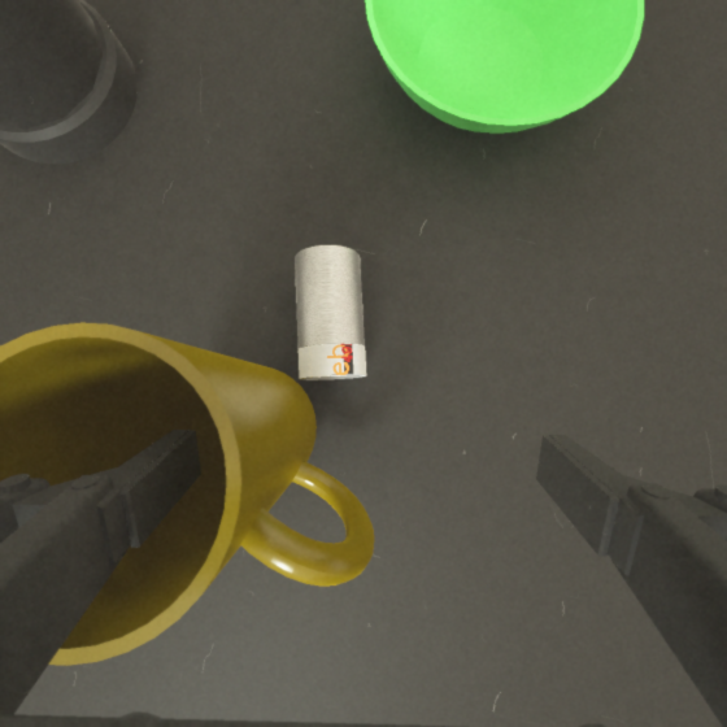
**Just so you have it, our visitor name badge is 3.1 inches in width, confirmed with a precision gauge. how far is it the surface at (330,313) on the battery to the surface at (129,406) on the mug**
3.4 inches

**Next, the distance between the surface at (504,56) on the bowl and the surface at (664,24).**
4 inches

